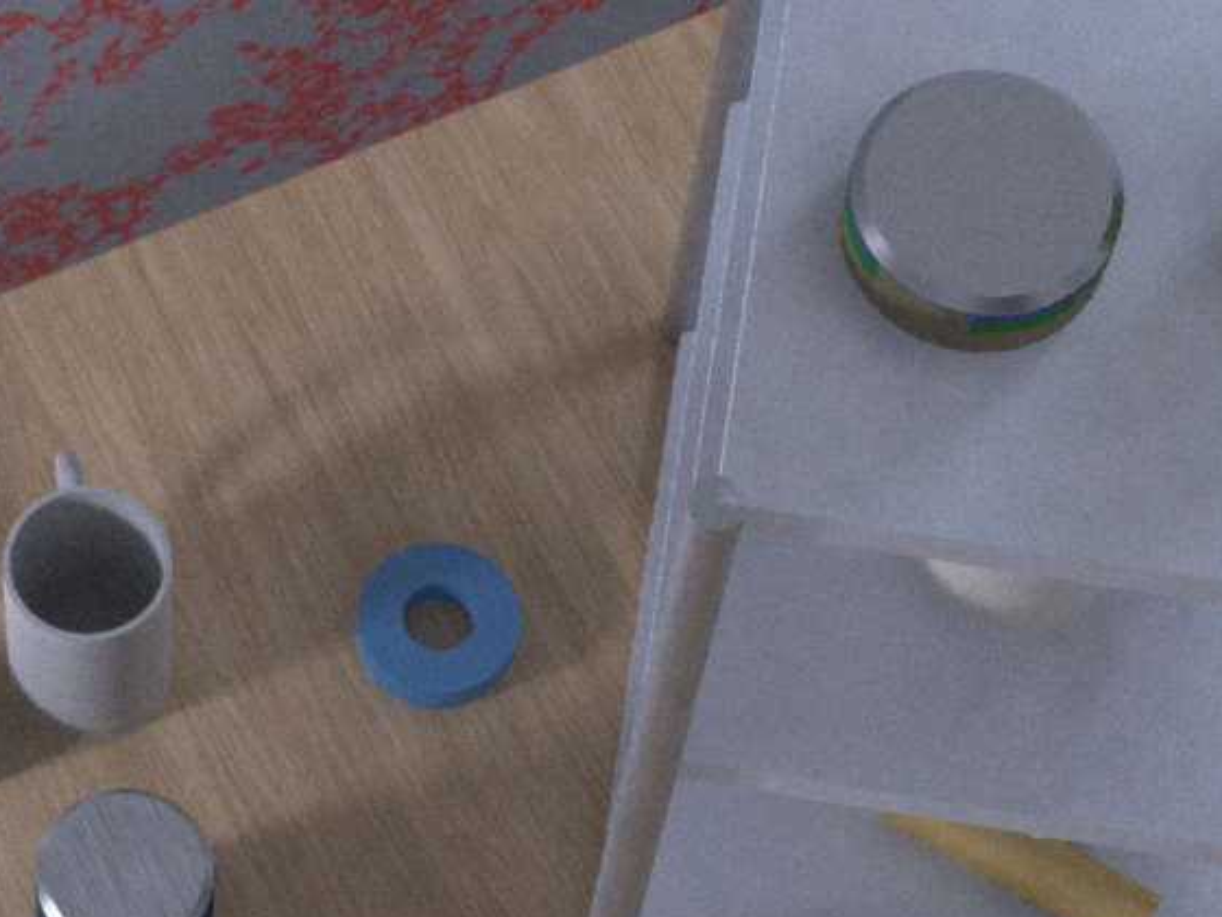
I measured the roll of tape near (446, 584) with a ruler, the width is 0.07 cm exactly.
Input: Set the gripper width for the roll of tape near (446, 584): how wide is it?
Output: 0.07 cm can't be right. It looks like about 0.07m.
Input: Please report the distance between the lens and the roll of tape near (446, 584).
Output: 2.31m
